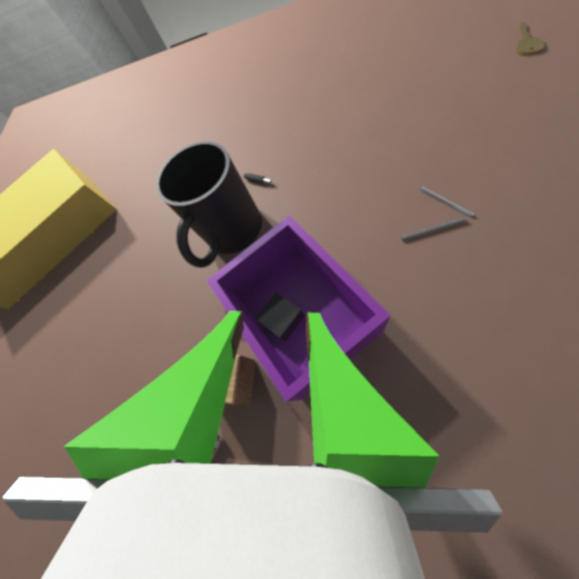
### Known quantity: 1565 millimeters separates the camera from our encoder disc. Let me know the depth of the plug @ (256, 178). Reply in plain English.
The plug @ (256, 178) is at a depth of 324 millimeters.

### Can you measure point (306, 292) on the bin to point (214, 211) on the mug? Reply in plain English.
Measured in 3D, the distance from point (306, 292) on the bin to point (214, 211) on the mug is 114 millimeters.

